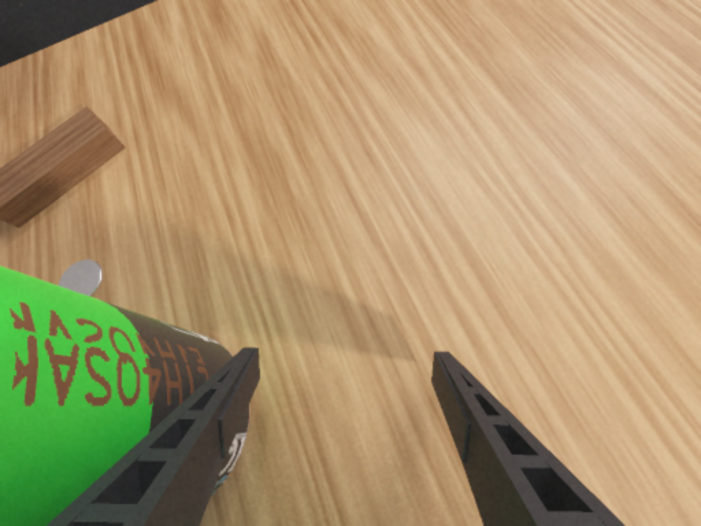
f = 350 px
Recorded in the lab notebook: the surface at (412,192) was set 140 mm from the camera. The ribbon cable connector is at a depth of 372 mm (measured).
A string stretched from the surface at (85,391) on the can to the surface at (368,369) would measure 79 mm.
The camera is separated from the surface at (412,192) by 140 mm.
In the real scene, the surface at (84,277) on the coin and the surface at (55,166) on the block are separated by 55 mm, point to point.
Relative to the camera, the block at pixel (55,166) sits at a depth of 158 mm.
